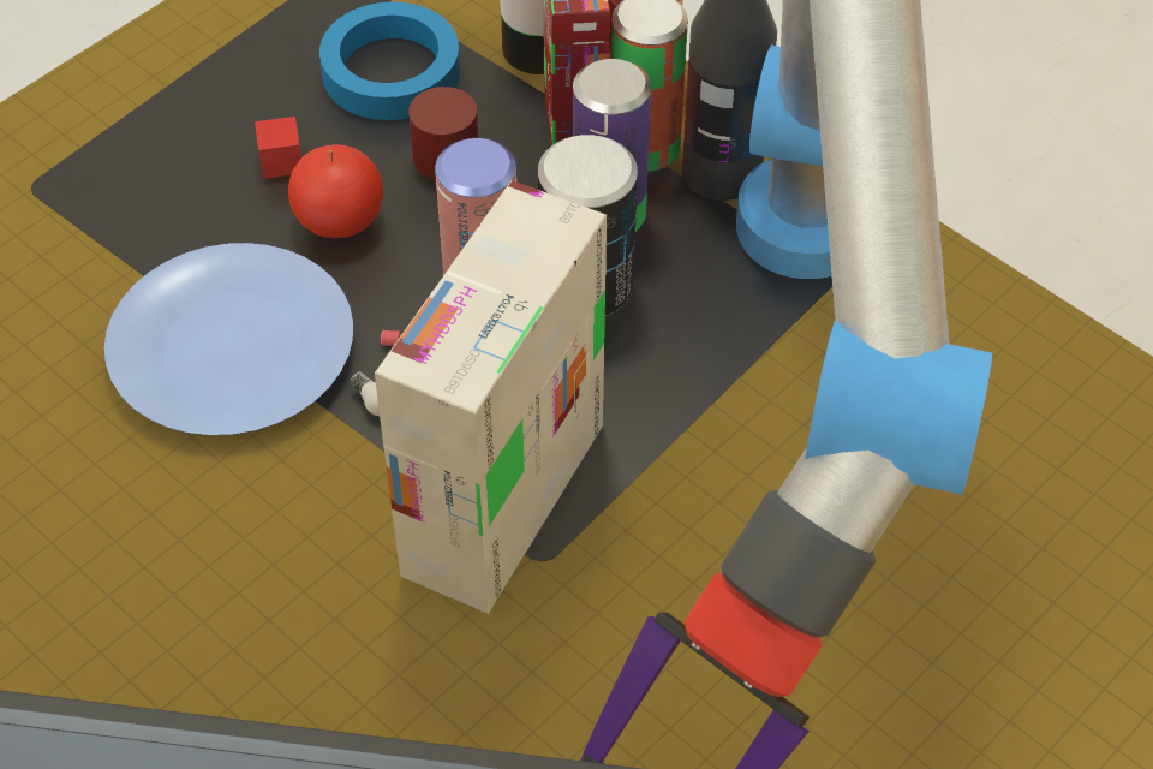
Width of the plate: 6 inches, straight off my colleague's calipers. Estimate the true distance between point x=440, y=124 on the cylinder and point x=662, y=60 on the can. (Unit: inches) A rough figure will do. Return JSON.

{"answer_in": 6}

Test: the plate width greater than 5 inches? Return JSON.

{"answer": true}

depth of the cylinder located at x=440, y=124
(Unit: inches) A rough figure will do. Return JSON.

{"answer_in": 52}

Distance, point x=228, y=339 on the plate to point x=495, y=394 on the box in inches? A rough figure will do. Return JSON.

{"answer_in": 12}

